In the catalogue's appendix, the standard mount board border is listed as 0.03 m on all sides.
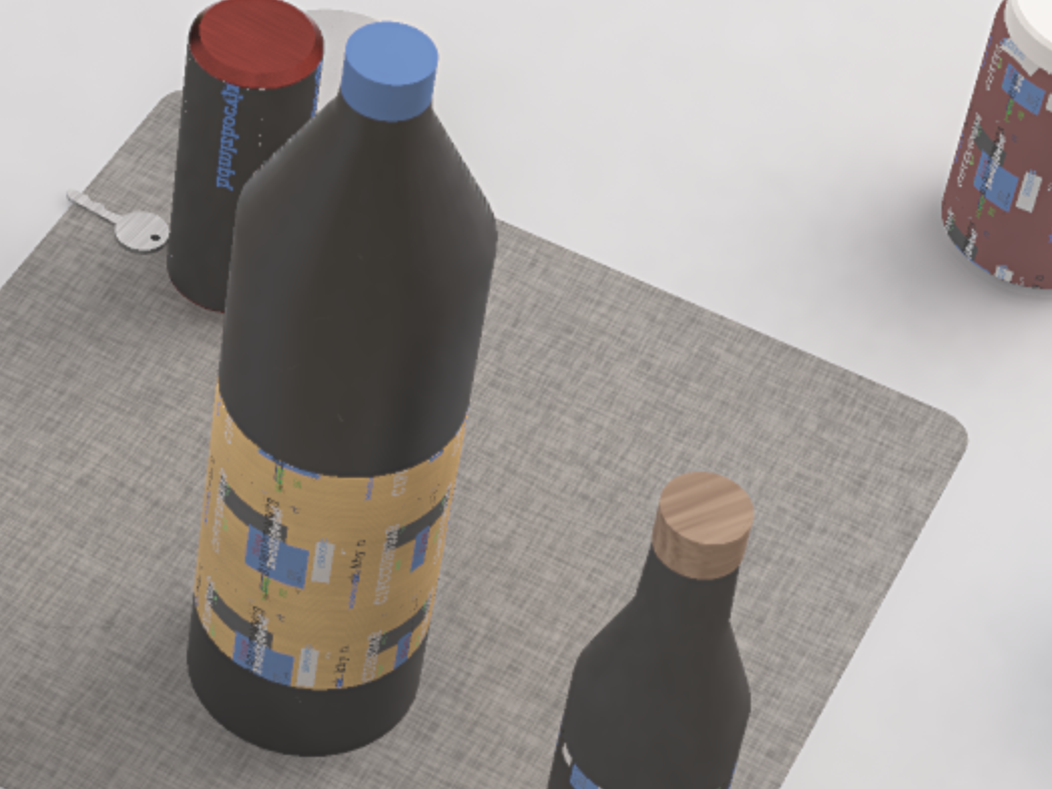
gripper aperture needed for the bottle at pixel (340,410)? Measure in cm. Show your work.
Distance from the camera ≈ 133.3 cm
Opposite edges: (217, 374), (468, 403)
Apparent size = sqrt((468 - 217)^2 + (403 - 374)^2) = 253 px
Focal length ≈ 3920 px
Physical size = distance from the camera * apparent size / focal length = 133.3 * 253 / 3920 = 8.6 cm
